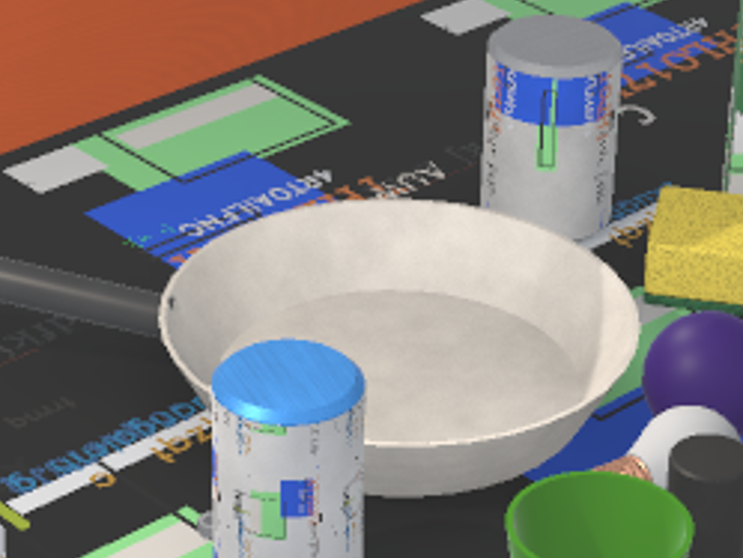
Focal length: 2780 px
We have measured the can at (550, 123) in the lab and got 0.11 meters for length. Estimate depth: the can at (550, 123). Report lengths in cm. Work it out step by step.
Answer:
True size ≈ 11.0 cm (your figure)
Edge pixels: (542, 225), (557, 17)
Size in the image = √((557 - 542)² + (225 - 17)²) = 209 px
Distance = focal length · true size / size in the image = 2780 · 11.0 / 209 = 146.3 cm
